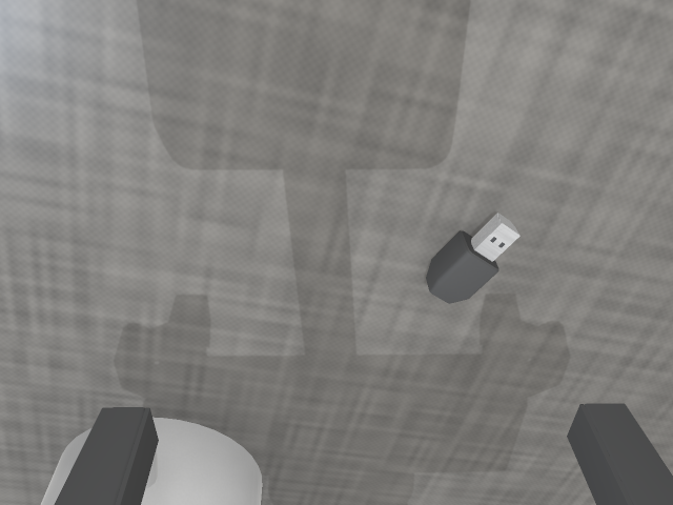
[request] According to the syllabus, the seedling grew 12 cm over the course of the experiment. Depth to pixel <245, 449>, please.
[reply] 24 cm.
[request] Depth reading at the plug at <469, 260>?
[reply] 16.8 cm.
